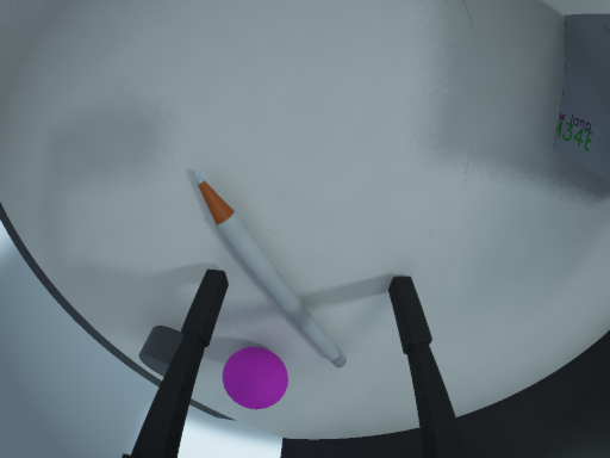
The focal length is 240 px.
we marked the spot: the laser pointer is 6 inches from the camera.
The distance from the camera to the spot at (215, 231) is 4 inches.
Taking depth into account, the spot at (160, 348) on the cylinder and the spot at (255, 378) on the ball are 3 inches apart.
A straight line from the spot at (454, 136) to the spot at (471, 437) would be 22 inches long.
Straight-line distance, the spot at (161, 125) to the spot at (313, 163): 2 inches.
